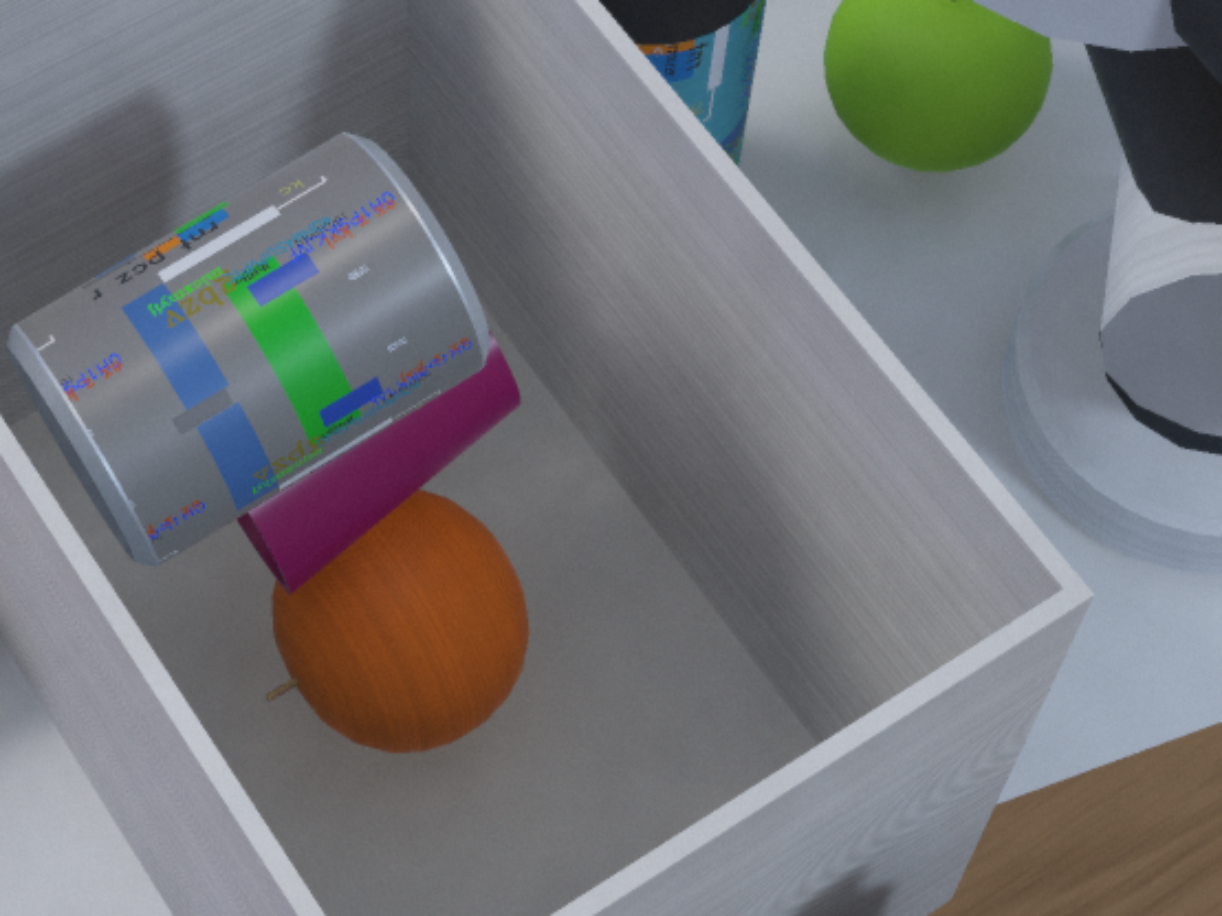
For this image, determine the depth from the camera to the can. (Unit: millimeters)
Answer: roughly 744 millimetres
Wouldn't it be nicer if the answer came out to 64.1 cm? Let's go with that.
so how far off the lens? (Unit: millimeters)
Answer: roughly 744 millimetres
